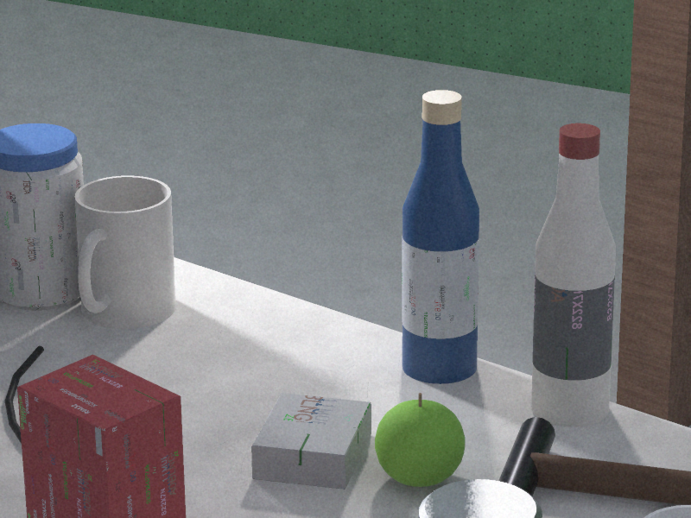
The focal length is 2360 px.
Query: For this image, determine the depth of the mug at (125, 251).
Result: around 6.3 ft
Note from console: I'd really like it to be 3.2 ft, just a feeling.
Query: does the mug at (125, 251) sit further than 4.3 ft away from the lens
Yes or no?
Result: yes
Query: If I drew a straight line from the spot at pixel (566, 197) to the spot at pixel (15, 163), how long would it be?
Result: around 1.6 ft
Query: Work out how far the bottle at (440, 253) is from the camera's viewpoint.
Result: around 6 ft
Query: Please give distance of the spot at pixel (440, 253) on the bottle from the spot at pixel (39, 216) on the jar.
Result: around 1.2 ft
